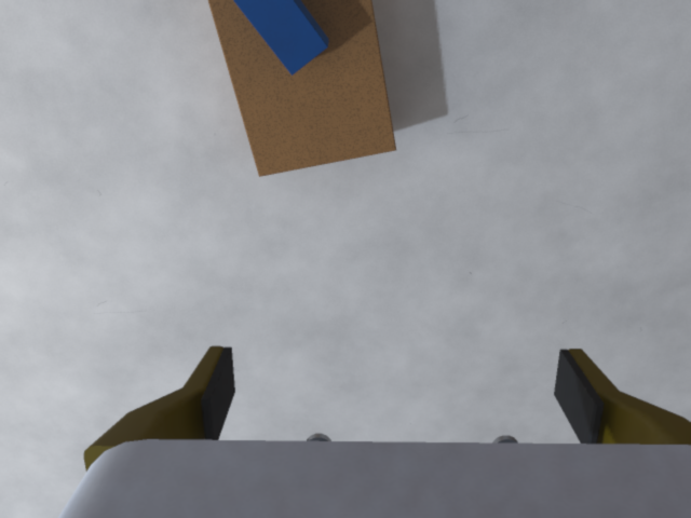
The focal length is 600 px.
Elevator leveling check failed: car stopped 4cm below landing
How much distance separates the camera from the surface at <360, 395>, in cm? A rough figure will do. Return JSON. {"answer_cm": 50}
